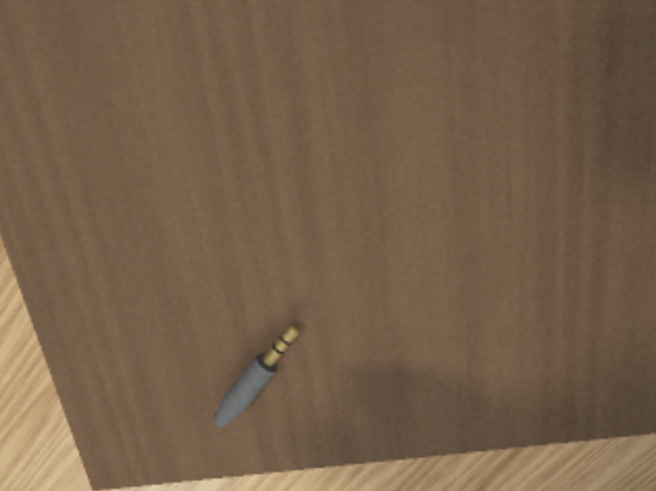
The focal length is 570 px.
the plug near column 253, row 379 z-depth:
15.4 centimetres
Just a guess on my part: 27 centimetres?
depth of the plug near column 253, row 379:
15.4 centimetres
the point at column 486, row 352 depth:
15.8 centimetres
